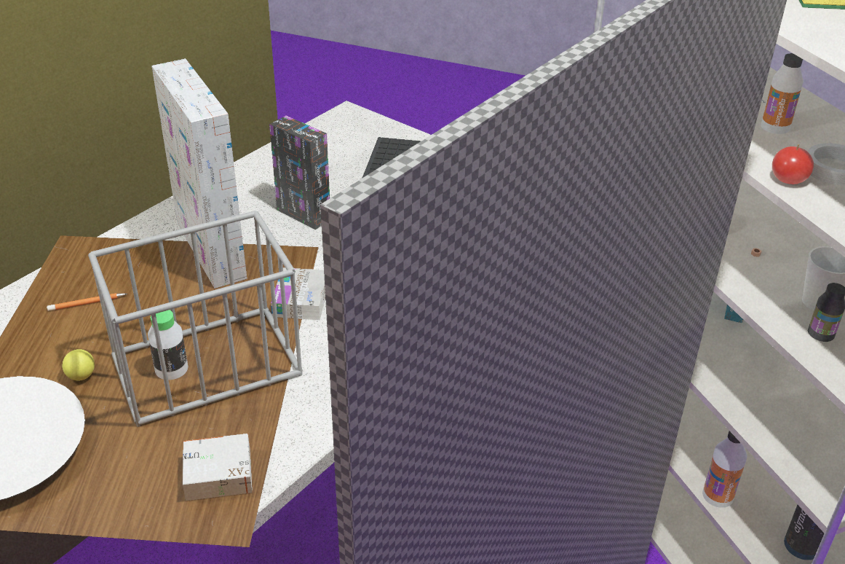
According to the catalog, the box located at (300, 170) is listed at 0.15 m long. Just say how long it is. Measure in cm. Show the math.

Real size = 15.0 cm, as given
There's nothing to calculate: the length is 15.0 cm.
